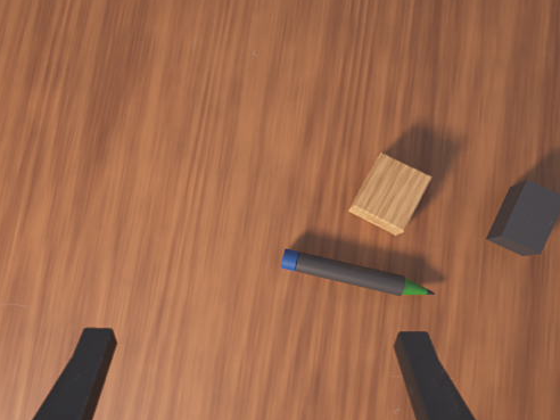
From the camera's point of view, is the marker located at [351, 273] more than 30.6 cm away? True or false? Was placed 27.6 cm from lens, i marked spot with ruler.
false
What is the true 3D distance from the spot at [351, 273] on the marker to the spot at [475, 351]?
9.8 cm
